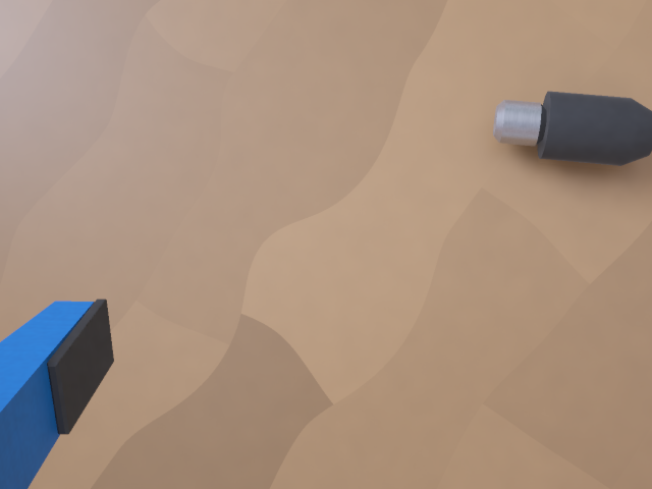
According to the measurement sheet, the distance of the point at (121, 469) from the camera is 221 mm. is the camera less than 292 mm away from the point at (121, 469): yes
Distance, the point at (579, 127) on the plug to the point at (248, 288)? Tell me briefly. 104 mm
